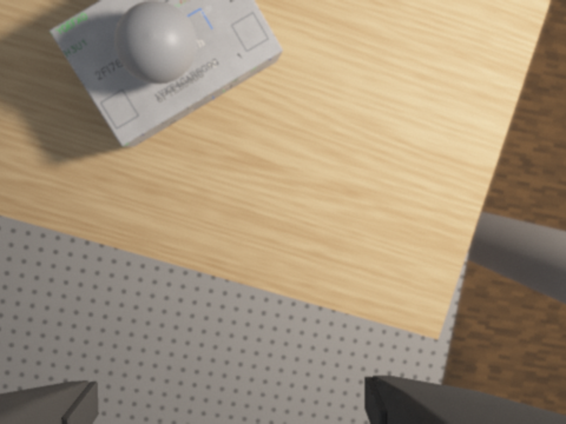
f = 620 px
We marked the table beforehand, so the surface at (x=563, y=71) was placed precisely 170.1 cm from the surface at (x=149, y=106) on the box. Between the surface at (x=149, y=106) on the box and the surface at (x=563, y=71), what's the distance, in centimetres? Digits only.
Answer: 170.1
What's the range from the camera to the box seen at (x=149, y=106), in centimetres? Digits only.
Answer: 64
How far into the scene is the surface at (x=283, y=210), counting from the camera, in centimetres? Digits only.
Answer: 74.9
